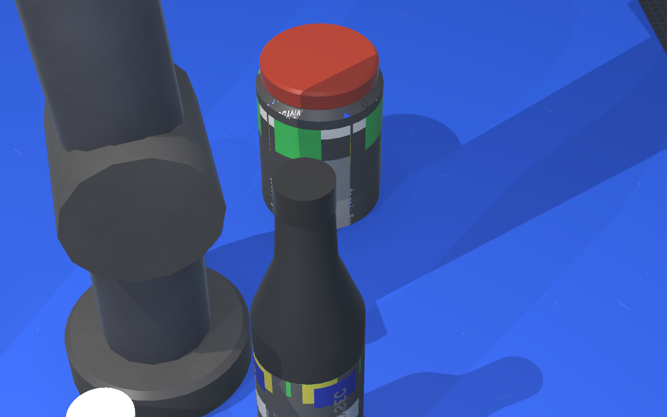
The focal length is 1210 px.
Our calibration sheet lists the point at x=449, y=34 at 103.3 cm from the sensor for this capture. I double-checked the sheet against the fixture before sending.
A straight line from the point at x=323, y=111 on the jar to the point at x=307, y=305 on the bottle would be 22.2 cm long.
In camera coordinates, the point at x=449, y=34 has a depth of 103.3 cm.
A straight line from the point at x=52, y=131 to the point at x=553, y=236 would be 37.5 cm long.
